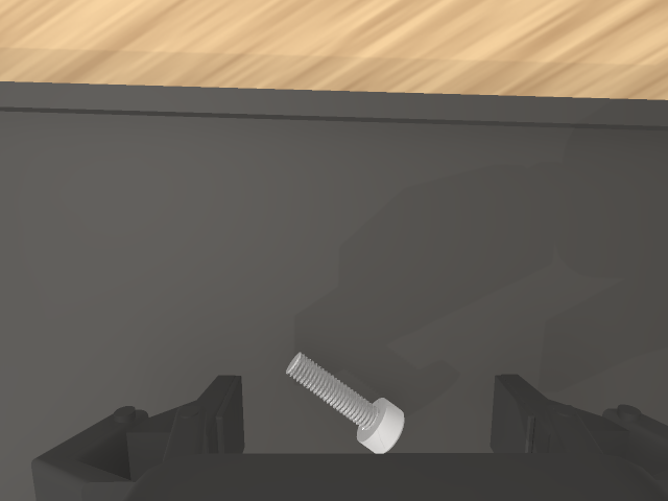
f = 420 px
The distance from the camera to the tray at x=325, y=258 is 130 mm.
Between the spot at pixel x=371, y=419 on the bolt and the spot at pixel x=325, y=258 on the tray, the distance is 51 mm.
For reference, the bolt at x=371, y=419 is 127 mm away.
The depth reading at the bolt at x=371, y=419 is 127 mm.
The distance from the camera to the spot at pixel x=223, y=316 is 134 mm.
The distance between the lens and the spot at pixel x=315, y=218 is 128 mm.
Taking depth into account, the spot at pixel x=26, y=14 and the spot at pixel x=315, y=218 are 105 mm apart.
